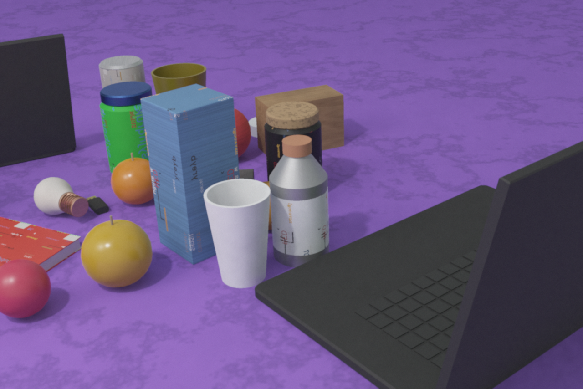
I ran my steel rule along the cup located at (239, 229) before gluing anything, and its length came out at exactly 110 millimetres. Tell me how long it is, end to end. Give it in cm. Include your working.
Physical span = 11.0 cm (from the question)
So the length is 11.0 cm.
